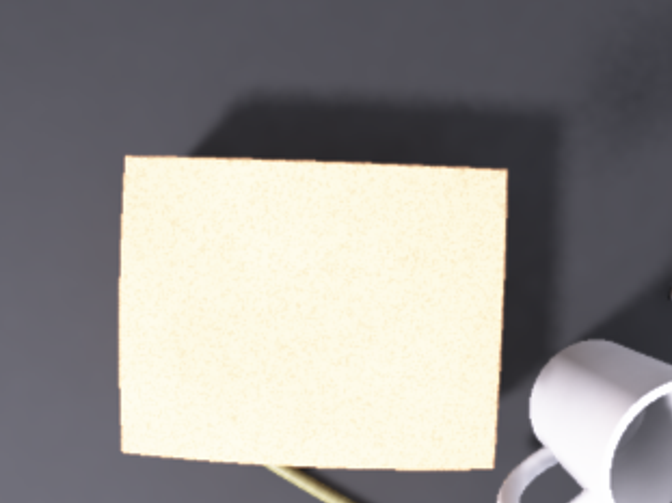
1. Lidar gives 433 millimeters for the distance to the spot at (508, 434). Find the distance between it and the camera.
The spot at (508, 434) has a depth from the camera of 433 millimeters.
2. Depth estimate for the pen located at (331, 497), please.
Relative to the camera, the pen located at (331, 497) sits at a depth of 427 millimeters.
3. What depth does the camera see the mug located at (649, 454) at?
Along the camera's viewing axis, the mug located at (649, 454) is 391 millimeters out.
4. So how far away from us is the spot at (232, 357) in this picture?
Seen from the camera, the spot at (232, 357) lies at a depth of 342 millimeters.
